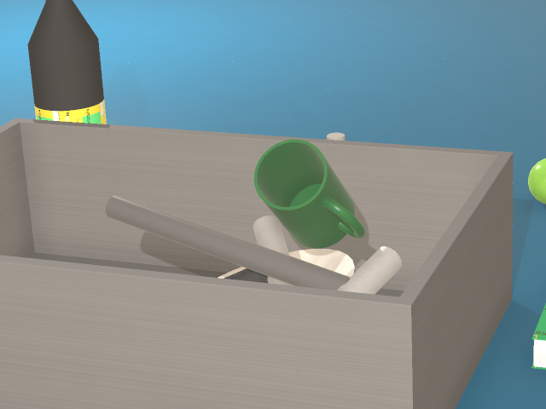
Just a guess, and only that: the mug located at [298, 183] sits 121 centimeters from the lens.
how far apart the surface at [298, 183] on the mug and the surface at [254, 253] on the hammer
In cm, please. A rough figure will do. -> 14 centimeters.
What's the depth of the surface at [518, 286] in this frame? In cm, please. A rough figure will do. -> 157 centimeters.
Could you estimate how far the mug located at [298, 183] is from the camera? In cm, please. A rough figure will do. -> 143 centimeters.
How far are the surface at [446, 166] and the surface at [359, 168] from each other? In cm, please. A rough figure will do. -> 10 centimeters.
